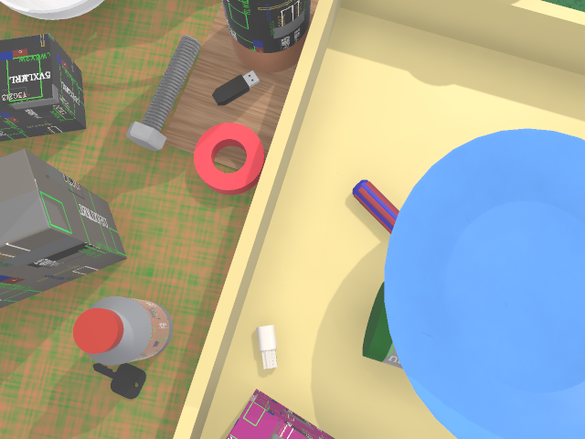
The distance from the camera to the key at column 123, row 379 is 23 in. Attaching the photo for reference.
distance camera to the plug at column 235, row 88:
25 in
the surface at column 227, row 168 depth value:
25 in
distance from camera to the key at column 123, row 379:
23 in
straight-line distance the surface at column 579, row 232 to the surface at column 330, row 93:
12 in
